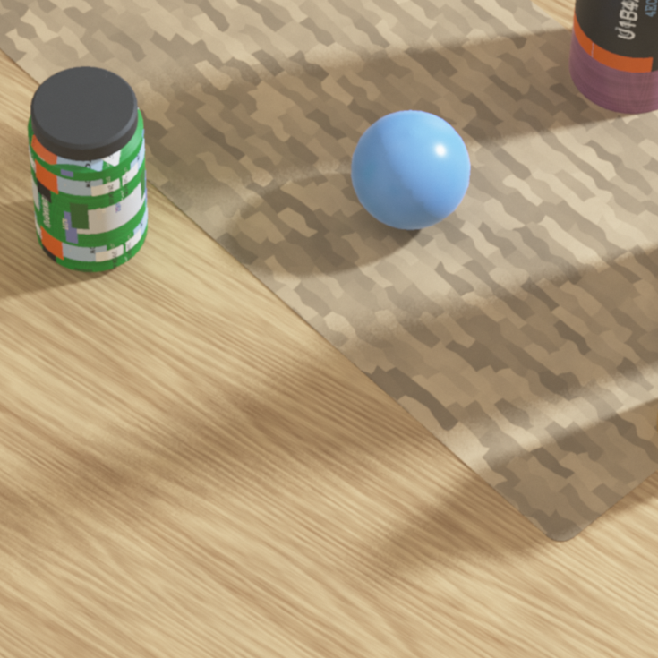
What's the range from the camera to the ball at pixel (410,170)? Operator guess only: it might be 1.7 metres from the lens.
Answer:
Looks like 2.05 metres.
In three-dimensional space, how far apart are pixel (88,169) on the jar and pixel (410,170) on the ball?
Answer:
Looks like 0.19 metres.
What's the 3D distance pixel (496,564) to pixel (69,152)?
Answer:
Roughly 0.34 metres in a straight line.
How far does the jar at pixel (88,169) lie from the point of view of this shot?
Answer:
It's roughly 1.99 metres from the lens.
